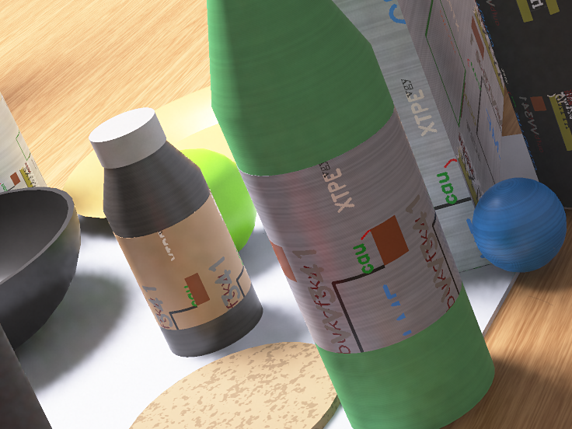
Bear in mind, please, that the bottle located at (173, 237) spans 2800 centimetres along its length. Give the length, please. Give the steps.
2800 centimetres can't be right, so I'll go by the picture.
Depth: about 67.0 cm
Edges: (116, 116), (225, 346)
Size in the image = sqrt((225 - 116)^2 + (346 - 116)^2) = 255 px
Focal length: about 1540 px
Actual size = depth * size in the image / focal length = 67.0 * 255 / 1540 = 11.1 cm
